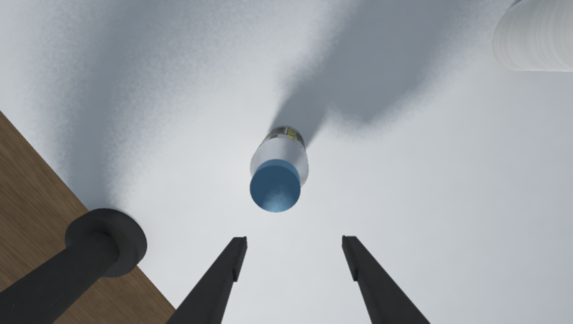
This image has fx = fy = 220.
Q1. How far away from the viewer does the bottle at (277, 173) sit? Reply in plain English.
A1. The camera is 126 millimetres from the bottle at (277, 173).

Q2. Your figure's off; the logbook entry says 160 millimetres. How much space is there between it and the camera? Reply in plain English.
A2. That's 160 millimetres.

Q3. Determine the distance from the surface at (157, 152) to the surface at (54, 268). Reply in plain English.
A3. 175 millimetres

